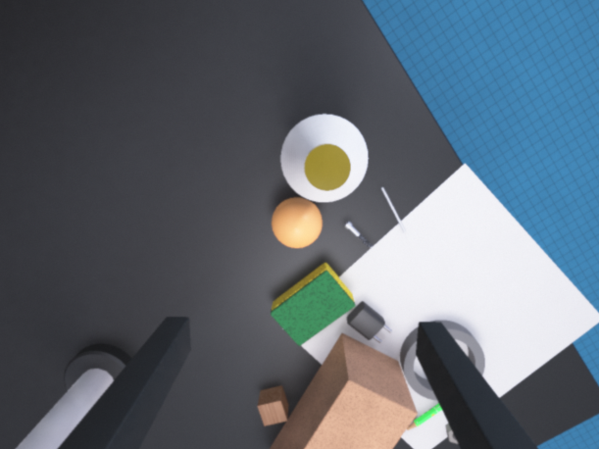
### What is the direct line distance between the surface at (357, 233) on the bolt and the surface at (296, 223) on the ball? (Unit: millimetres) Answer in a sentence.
It comes to 89 mm.

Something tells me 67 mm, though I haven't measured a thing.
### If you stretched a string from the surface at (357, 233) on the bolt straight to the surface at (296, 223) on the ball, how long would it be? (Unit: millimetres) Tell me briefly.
Somewhere around 89 mm.

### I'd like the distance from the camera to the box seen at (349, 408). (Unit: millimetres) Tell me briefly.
Approximately 429 mm.

